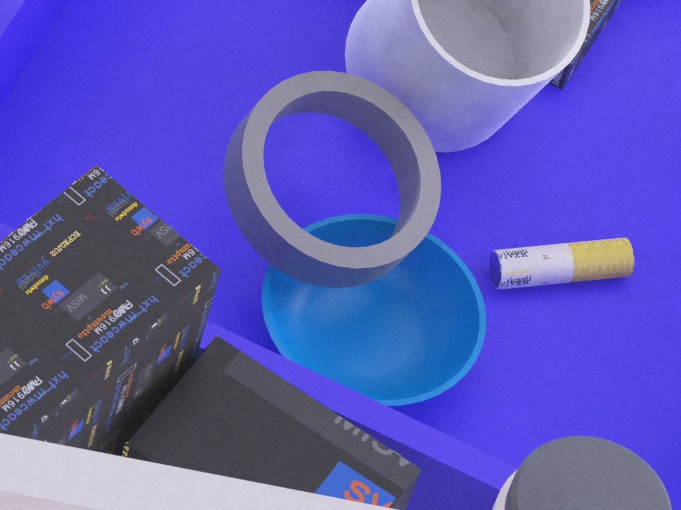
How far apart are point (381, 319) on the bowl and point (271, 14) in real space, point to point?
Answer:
The vector from point (381, 319) on the bowl to point (271, 14) has a length of 17.9 cm.
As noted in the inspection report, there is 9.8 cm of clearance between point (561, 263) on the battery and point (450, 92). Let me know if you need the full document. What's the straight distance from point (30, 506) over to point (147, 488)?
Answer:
The Euclidean distance from point (30, 506) to point (147, 488) measures 3.6 cm.
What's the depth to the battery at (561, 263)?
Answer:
The camera sees the battery at (561, 263) at a depth of 169.9 cm.
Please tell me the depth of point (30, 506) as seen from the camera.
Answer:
Point (30, 506) has a depth from the camera of 113 cm.
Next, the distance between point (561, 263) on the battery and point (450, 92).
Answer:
Straight-line distance, point (561, 263) on the battery to point (450, 92): 9.8 cm.
